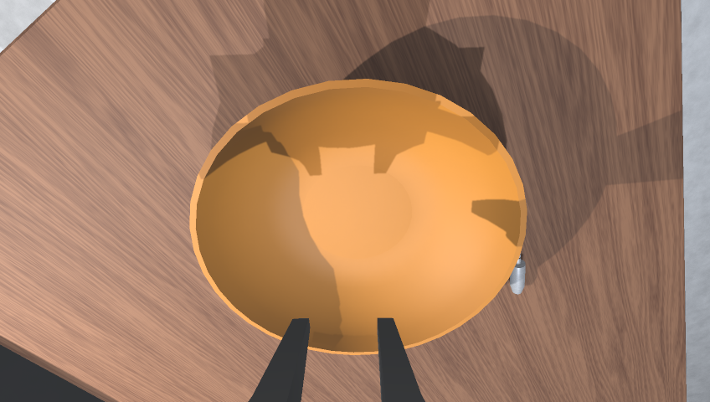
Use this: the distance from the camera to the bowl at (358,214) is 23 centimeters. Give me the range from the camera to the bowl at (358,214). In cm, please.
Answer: 23 centimeters.
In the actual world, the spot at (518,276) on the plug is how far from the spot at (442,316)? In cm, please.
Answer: 8.1 centimeters.
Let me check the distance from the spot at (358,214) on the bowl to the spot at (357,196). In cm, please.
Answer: 1.7 centimeters.
